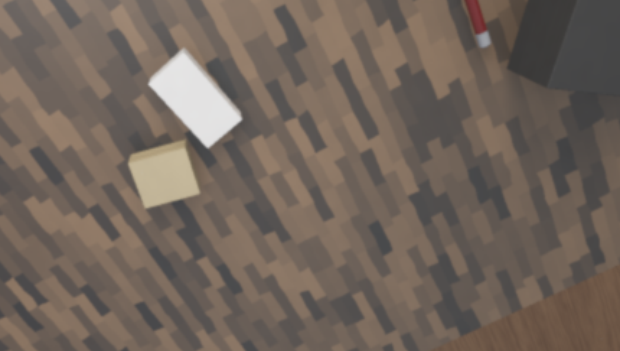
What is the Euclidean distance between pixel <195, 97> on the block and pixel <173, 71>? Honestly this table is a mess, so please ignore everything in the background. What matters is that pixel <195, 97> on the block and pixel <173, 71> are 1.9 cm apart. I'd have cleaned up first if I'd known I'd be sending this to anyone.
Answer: 1.9 cm
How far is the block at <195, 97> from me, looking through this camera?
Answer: 35.2 cm
